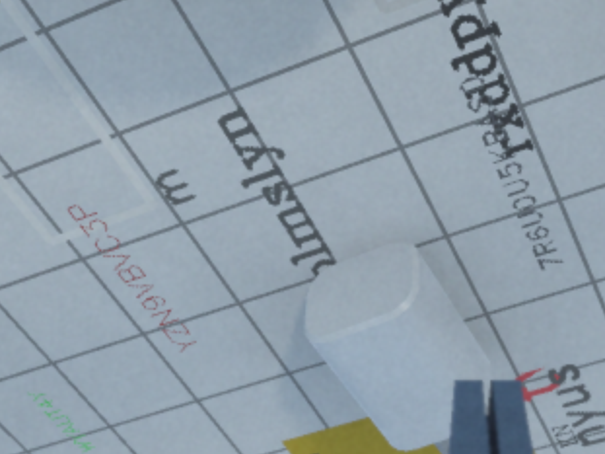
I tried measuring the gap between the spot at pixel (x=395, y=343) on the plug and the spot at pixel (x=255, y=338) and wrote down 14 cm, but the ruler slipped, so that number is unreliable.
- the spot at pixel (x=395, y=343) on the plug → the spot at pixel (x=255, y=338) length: 5 cm
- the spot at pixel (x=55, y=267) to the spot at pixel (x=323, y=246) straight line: 7 cm
